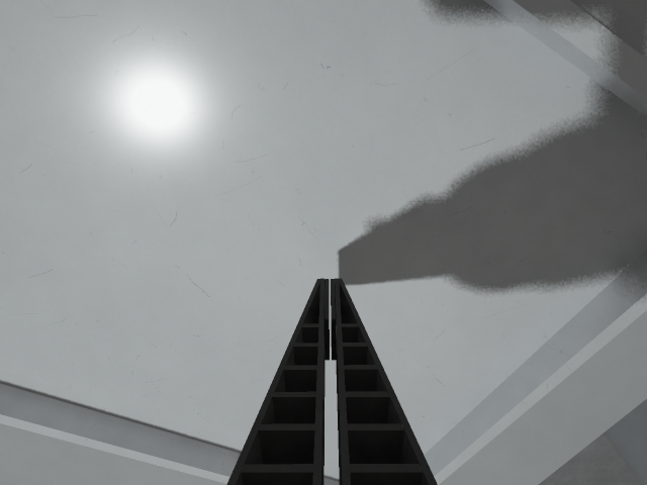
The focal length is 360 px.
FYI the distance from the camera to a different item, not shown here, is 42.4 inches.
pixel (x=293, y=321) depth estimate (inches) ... 6.8
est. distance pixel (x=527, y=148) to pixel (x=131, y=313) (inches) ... 7.1
